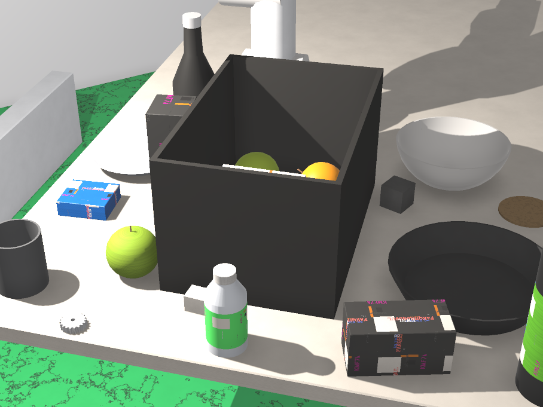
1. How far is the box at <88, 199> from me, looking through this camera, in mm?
1428mm from the camera.
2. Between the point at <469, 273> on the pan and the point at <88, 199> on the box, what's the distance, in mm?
~623mm
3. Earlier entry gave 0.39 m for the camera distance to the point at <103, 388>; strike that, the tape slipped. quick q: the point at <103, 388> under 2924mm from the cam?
Yes.
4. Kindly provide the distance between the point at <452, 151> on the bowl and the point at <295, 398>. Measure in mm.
Somewhere around 848mm.
